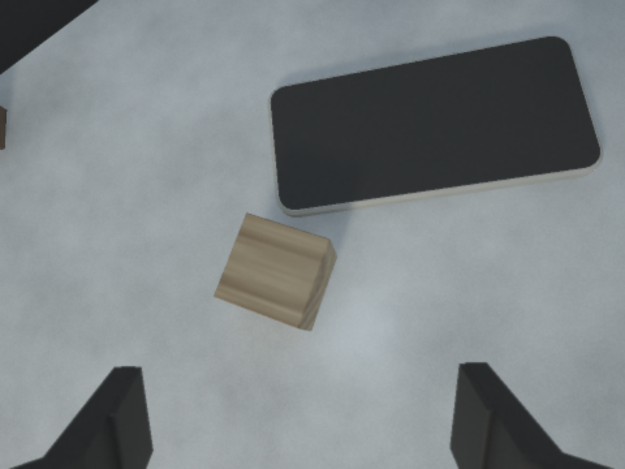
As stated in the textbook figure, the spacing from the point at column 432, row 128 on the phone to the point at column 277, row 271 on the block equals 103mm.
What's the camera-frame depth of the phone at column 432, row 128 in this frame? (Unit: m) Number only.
0.213
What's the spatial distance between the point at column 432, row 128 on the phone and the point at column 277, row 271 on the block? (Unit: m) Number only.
0.103
